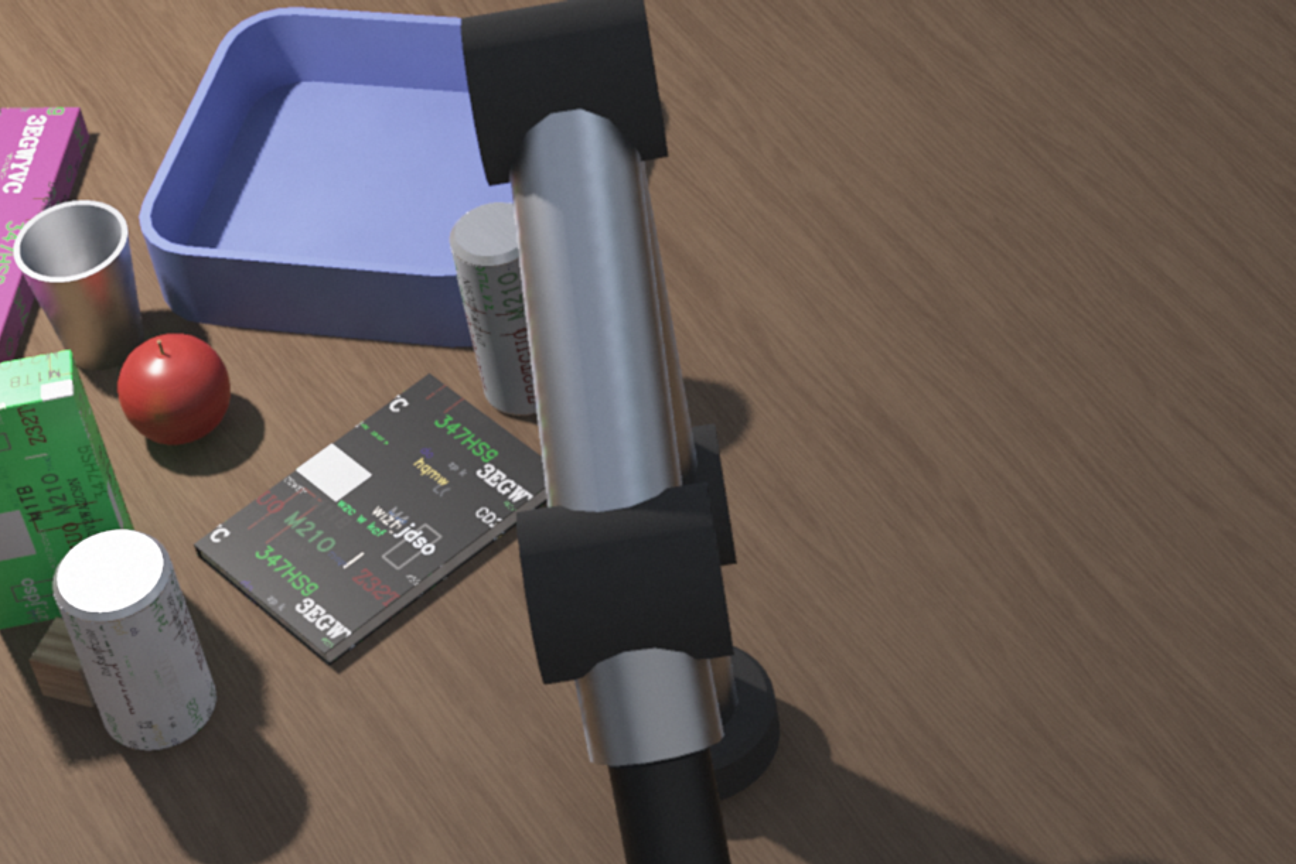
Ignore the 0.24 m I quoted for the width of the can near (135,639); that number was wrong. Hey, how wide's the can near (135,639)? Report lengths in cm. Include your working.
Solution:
Depth ≈ 194.4 cm
Endpoints: (81, 661), (190, 619)
Size in pixels = √((190 - 81)² + (661 - 619)²) = 117 px
Focal length ≈ 3530 px
Real size = depth · size in pixels / focal length = 194.4 · 117 / 3530 = 6.4 cm
